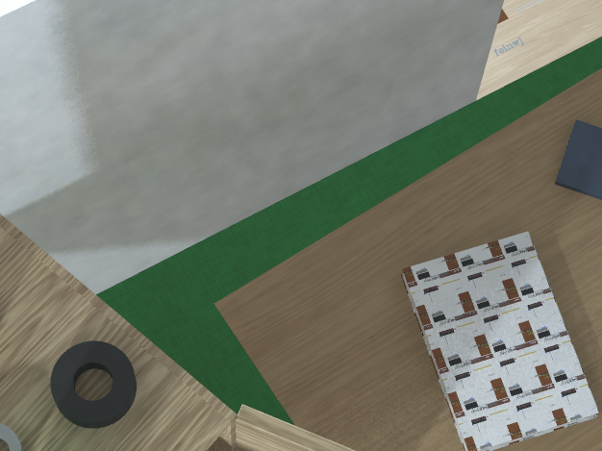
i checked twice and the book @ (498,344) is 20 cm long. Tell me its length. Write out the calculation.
Real span: about 20.0 cm (as stated)
So the length is 20.0 cm.
